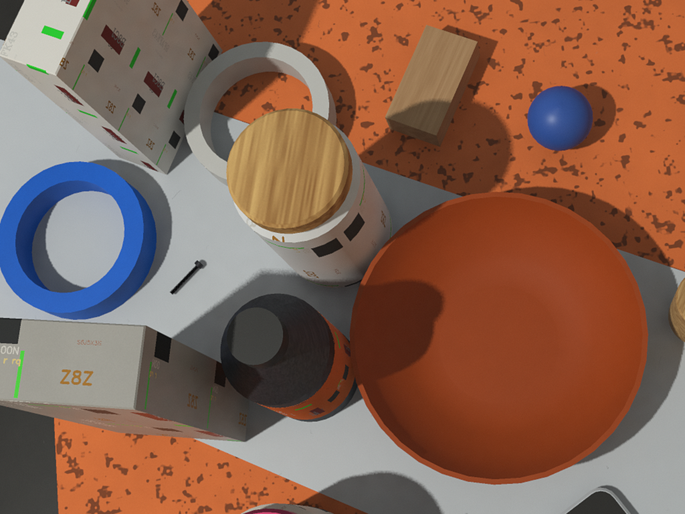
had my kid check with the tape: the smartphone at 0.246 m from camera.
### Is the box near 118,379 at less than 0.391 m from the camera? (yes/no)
No.

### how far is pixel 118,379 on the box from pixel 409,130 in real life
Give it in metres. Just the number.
0.278

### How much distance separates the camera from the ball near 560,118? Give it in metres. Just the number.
0.674

